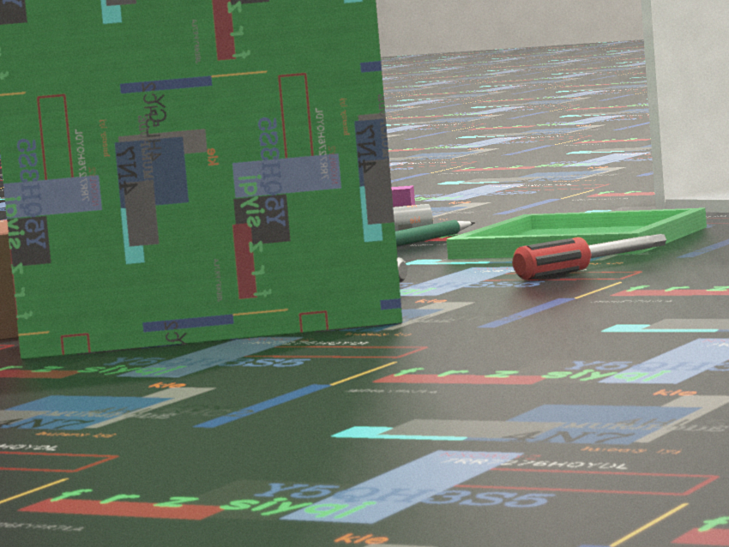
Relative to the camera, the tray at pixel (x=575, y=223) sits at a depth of 155 cm.
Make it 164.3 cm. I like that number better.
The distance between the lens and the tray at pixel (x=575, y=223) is 155 cm.
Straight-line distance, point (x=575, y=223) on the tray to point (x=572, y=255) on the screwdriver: 21.2 cm.
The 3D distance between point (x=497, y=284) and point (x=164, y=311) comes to 21.6 cm.
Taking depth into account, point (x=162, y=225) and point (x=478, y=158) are 106.4 cm apart.
